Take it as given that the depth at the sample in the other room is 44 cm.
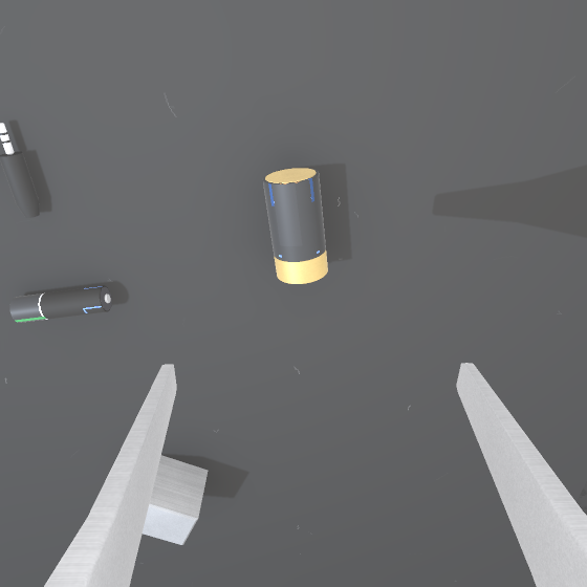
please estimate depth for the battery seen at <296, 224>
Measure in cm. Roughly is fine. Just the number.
22
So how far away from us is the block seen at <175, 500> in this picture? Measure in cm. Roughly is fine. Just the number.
30
